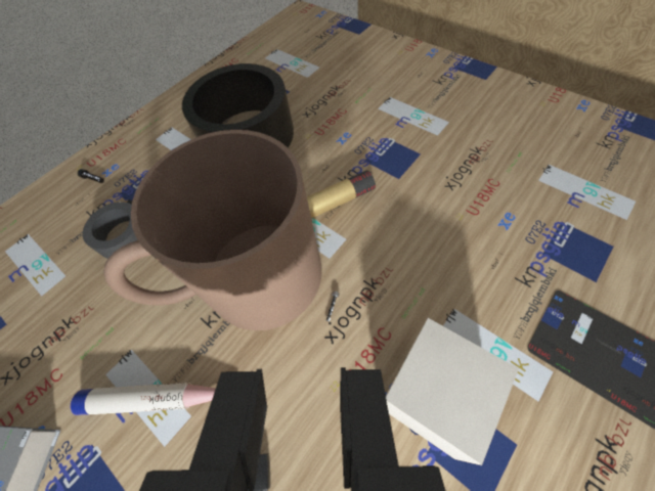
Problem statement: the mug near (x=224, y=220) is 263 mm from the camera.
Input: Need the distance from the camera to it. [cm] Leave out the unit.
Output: 26.3
